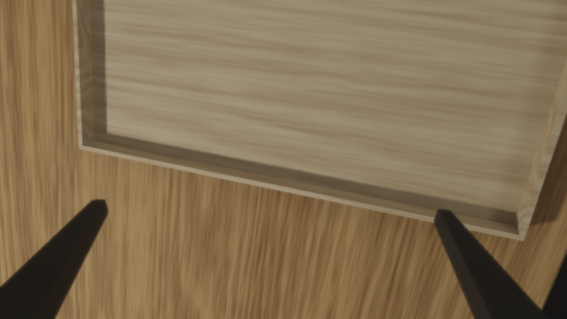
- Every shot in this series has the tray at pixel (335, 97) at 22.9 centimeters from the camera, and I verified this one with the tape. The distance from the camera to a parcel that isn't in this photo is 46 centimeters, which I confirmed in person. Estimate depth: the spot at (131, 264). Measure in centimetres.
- 30.5 centimeters
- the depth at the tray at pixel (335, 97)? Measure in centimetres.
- 22.9 centimeters
